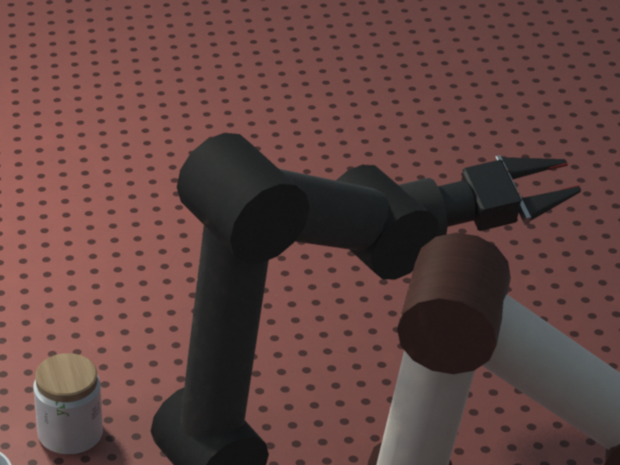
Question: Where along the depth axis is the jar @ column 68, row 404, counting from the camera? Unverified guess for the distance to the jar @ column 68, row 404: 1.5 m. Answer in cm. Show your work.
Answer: Real size ≈ 7.9 cm
Edge pixels: (35, 405), (101, 401)
Apparent size = √((101 − 35)² + (405 − 401)²) = 66 px
Focal length ≈ 1750 px
Distance from the camera = focal length × real size ÷ apparent size = 1750 × 7.9 ÷ 66 = 209.5 cm
